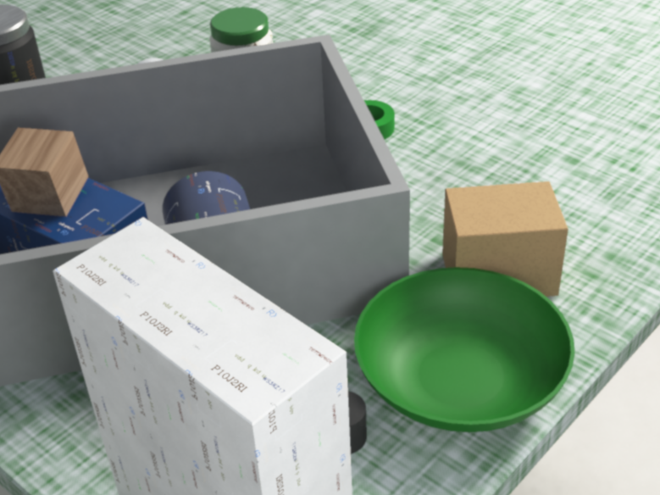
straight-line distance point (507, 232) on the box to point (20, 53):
52.3 centimetres
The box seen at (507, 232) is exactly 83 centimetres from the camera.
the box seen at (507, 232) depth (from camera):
83 centimetres
